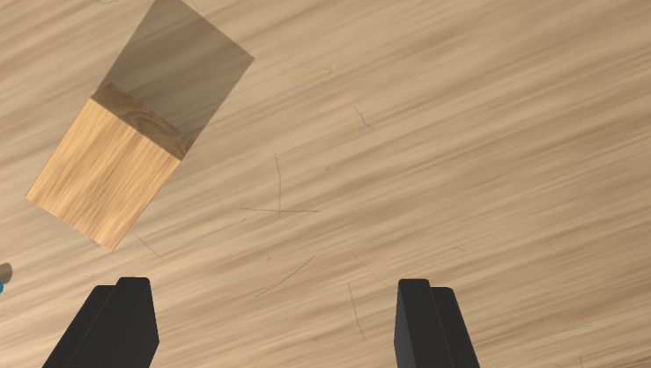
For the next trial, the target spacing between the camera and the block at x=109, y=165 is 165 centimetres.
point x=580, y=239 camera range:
29 centimetres
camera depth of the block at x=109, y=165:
24 centimetres
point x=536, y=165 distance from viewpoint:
27 centimetres
